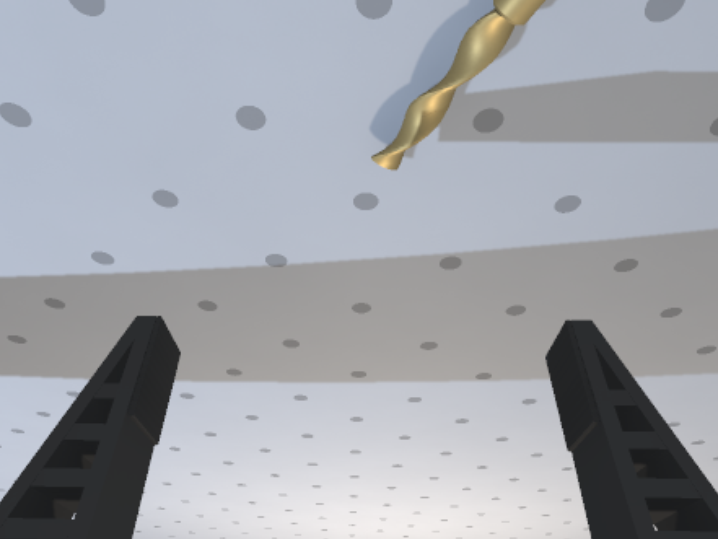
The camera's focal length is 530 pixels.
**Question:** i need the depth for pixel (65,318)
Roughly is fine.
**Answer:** Close to 0.27 metres.

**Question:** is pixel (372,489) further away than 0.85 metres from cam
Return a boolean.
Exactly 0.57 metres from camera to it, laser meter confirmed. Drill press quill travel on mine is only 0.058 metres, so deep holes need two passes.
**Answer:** False

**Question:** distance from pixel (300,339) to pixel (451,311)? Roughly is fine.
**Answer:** It comes to 0.09 metres.

